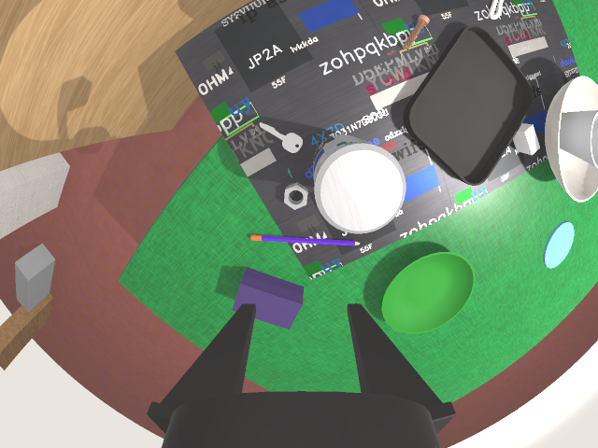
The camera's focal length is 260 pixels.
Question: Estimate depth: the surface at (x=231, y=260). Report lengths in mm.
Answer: 341 mm.

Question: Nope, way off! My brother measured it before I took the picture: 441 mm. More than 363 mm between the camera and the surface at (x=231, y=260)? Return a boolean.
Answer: True

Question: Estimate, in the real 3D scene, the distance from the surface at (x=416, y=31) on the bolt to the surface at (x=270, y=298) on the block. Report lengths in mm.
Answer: 471 mm.

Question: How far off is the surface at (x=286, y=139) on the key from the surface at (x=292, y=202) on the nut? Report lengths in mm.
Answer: 93 mm.

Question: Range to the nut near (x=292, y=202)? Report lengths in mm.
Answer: 383 mm.

